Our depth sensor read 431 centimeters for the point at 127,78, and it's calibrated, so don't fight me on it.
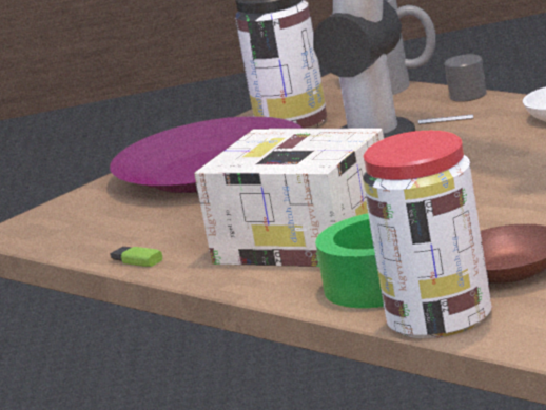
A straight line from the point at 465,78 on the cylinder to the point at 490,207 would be 24 centimeters long.
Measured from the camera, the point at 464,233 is 140 centimeters away.
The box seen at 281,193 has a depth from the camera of 155 centimeters.
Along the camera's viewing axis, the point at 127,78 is 431 centimeters out.
